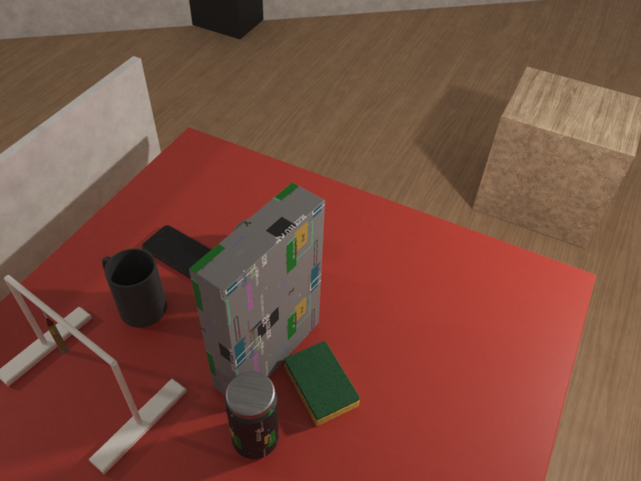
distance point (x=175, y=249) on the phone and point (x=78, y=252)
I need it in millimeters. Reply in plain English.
I get 177 mm.
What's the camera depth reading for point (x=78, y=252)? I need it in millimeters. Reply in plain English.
Maybe 1106 mm.
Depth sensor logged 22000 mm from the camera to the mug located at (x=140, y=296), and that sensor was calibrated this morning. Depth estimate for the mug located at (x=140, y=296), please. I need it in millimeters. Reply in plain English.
That 22000 mm doesn't fit this picture. I'd estimate 944 mm.
